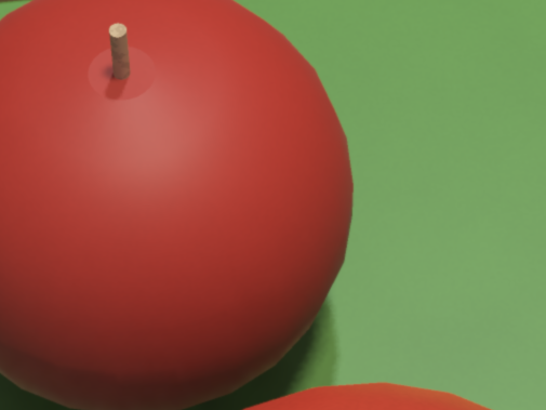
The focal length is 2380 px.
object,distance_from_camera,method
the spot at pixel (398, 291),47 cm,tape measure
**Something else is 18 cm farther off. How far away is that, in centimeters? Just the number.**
65

